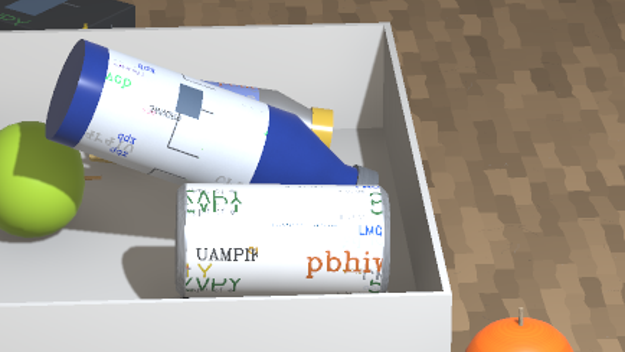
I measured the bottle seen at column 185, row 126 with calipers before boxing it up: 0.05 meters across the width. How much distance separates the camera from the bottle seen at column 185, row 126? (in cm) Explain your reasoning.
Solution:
Physical size = 5.0 cm (from the question)
Edges: (200, 182), (231, 92)
Size in pixels = sqrt((231 - 200)^2 + (182 - 92)^2) = 95 px
Focal length: about 3600 px
Depth = focal length * physical size / size in pixels = 3600 * 5.0 / 95 = 189.5 cm
